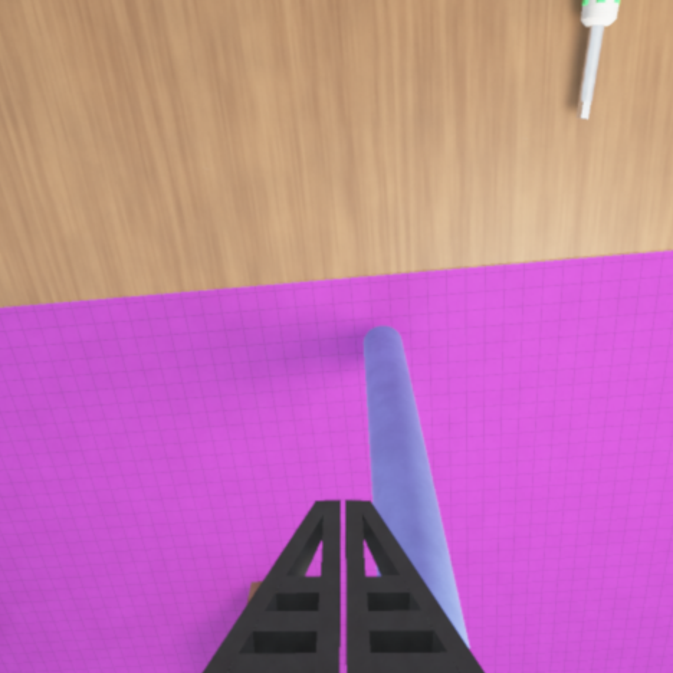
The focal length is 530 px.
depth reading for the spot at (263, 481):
141 cm
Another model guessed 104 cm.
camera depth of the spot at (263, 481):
141 cm
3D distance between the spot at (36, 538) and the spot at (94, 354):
62 cm
